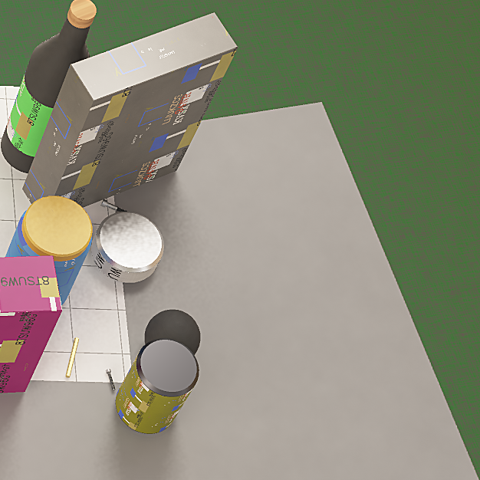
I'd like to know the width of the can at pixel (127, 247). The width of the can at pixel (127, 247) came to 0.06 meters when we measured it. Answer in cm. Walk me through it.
Physical span ≈ 6.0 cm (from the question)
So the width is 6.0 cm.
